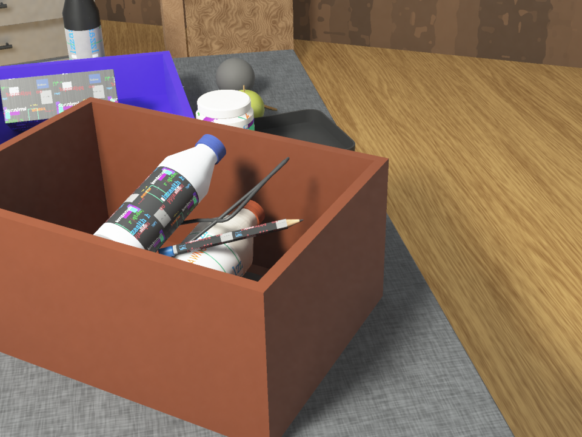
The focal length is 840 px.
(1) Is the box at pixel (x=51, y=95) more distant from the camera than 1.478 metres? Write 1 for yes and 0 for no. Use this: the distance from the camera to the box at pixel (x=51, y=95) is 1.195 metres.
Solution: 0
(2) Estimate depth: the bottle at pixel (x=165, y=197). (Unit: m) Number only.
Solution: 0.764
